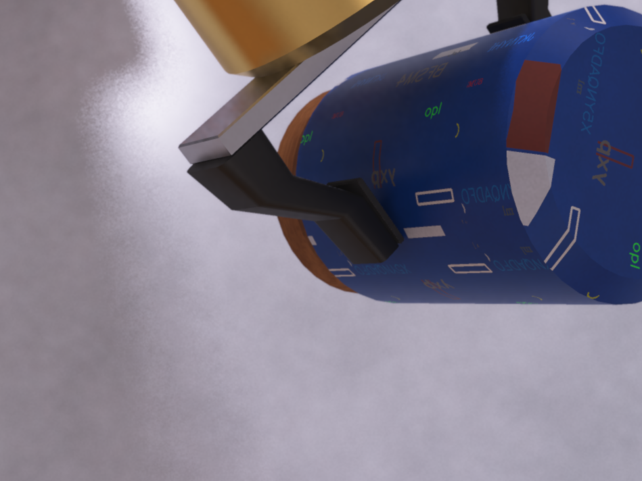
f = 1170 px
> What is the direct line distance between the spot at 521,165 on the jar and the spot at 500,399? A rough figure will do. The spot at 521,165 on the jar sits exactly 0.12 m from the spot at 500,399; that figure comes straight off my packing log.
The vector from the spot at 521,165 on the jar to the spot at 500,399 has a length of 0.12 m.
